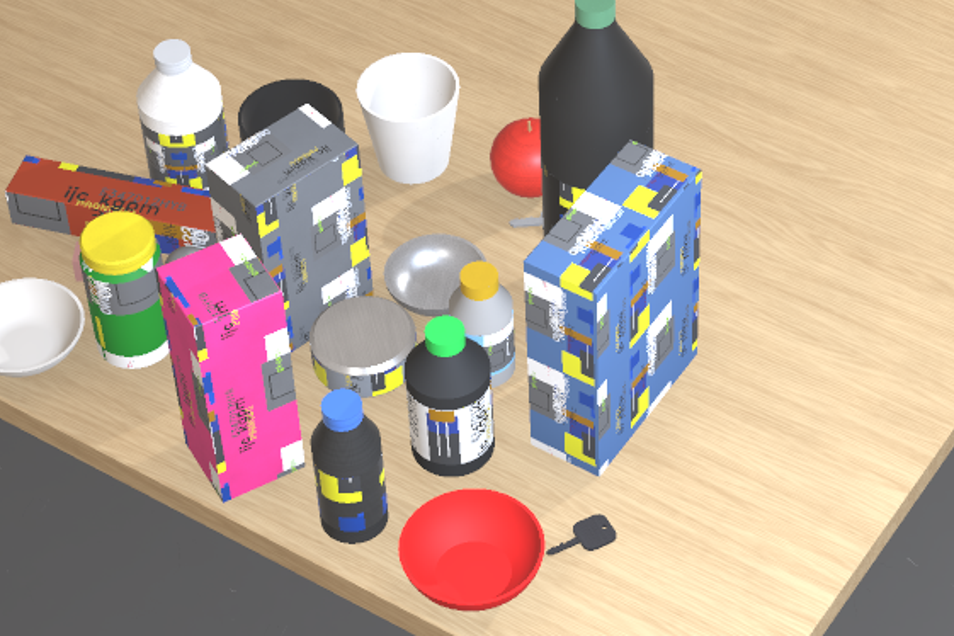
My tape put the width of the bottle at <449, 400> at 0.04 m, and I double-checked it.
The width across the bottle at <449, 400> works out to 0.04 m.
